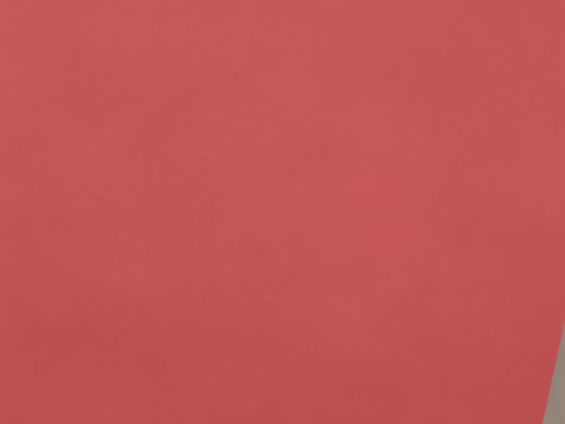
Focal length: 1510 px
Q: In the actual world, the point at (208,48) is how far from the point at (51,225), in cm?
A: Approximately 5.9 cm.
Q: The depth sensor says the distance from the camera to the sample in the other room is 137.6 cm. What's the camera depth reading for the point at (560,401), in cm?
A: Approximately 49.8 cm.
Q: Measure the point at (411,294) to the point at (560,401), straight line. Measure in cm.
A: Approximately 19 cm.
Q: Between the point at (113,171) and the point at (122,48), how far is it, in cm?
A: Approximately 3 cm.
